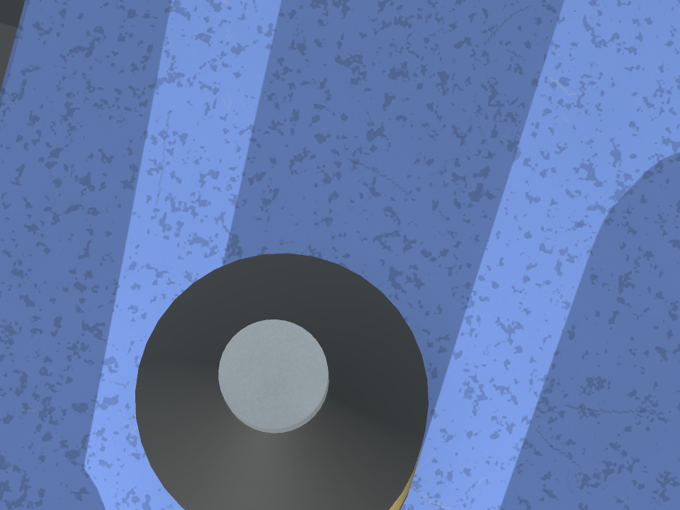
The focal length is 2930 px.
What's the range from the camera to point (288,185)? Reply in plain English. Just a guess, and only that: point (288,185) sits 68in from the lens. The depth is 44in.
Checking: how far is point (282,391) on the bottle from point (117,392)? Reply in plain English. ~13in
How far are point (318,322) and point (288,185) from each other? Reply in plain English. 11in
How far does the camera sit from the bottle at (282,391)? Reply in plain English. 31in, roughly.
